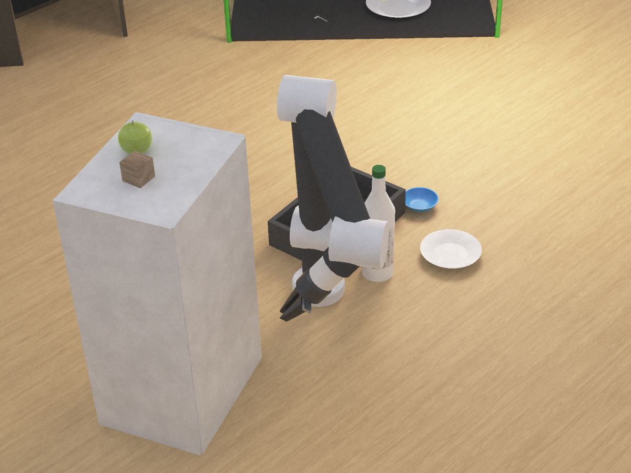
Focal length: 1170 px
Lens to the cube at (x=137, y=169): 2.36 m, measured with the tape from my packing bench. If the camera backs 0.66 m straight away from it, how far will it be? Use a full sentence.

That comes to 3.02 m.

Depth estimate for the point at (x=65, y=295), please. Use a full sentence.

The point at (x=65, y=295) is at a depth of 3.15 m.

